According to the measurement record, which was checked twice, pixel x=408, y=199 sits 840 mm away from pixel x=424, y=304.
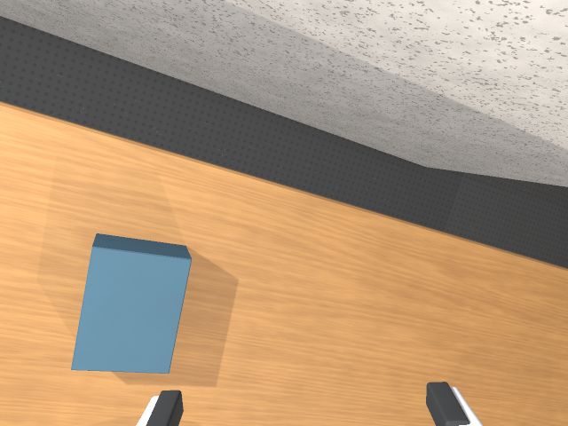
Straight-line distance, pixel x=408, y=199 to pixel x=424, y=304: 840 mm.
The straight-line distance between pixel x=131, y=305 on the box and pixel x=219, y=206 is 83 mm.
